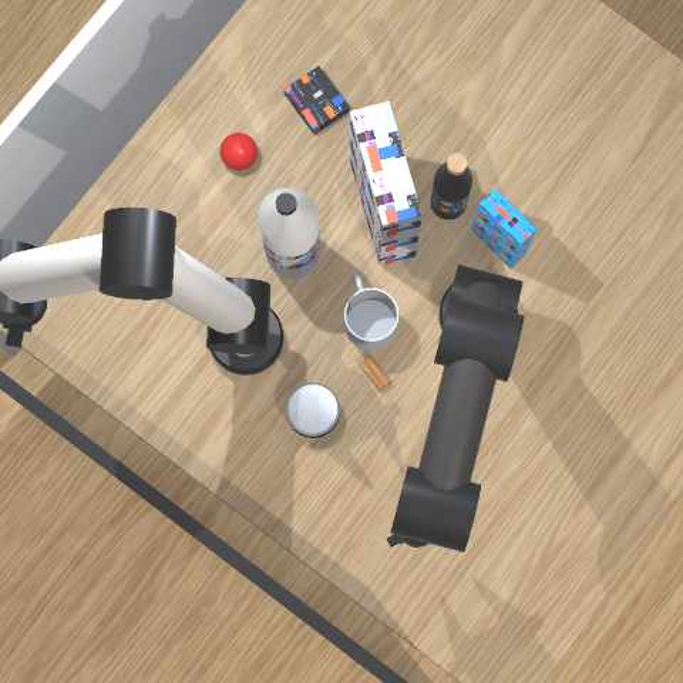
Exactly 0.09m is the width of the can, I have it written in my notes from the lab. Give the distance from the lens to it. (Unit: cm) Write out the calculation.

True size ~ 9.0 cm (given)
Opposite edges: (286, 410), (339, 410)
Apparent size = 339 - 286 = 53 px
Focal length ~ 1680 px
Distance from the camera = focal length * true size / apparent size = 1680 * 9.0 / 53 = 285.3 cm
